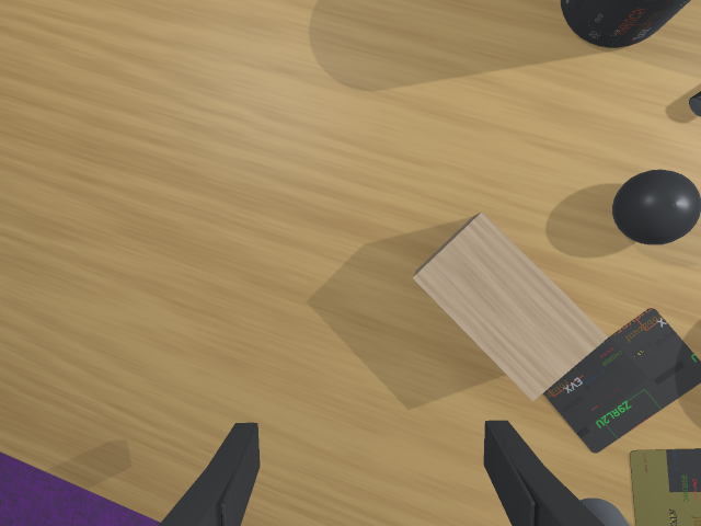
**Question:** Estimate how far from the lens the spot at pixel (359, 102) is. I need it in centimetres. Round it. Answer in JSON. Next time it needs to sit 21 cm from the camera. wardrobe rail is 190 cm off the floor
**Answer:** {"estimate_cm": 31}

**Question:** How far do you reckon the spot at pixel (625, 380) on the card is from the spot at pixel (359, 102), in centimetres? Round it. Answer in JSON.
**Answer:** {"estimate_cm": 25}

